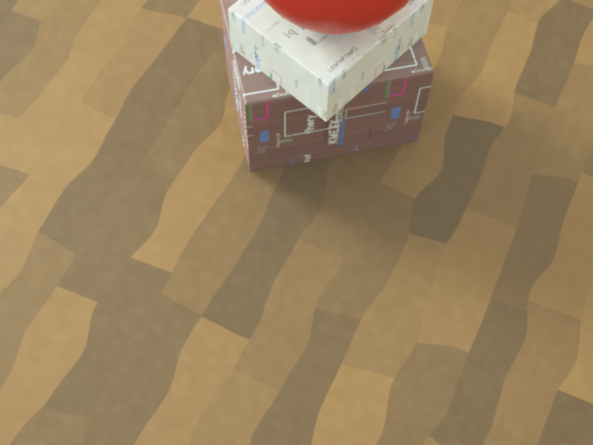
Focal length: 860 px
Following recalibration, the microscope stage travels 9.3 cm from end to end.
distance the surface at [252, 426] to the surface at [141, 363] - 5.7 cm
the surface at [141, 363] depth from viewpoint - 38.3 cm
